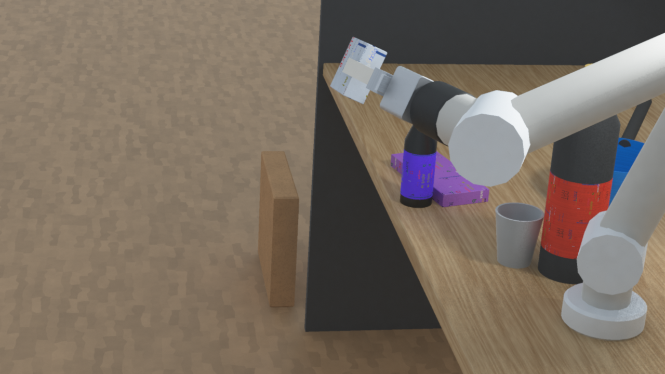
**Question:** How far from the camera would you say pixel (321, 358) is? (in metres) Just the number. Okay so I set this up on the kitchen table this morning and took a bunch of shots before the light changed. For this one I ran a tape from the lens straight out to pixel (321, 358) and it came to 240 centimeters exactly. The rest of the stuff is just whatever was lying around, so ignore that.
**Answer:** 2.4

